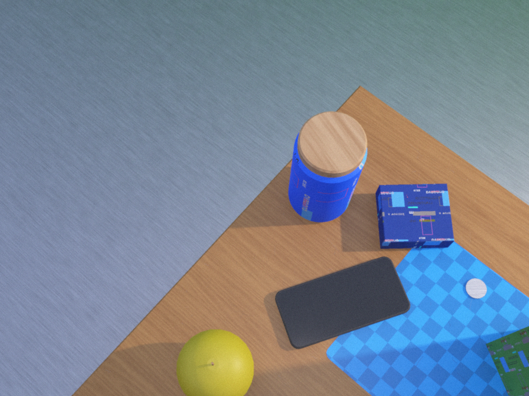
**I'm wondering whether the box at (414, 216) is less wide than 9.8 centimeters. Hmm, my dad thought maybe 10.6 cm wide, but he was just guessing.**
yes

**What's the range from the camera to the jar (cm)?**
About 62.1 centimeters from the camera.

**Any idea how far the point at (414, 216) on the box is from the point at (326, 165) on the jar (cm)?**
Somewhere around 16.6 centimeters.

